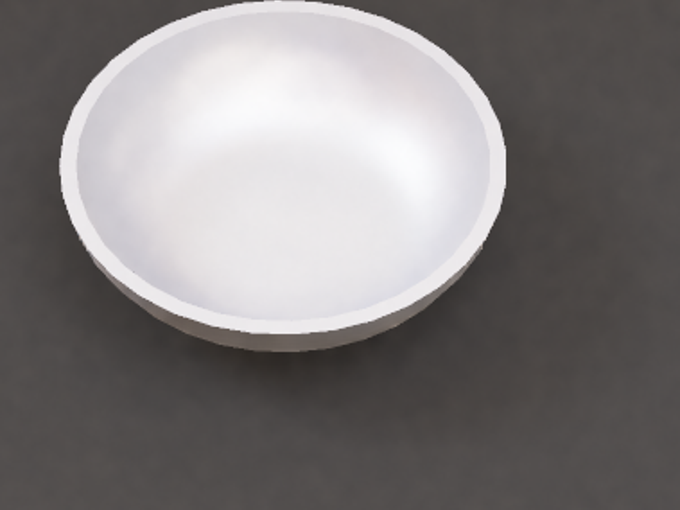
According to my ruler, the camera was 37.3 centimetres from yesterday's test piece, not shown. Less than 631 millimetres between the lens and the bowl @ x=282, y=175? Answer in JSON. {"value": true}
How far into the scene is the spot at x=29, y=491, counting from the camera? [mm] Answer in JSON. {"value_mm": 499}
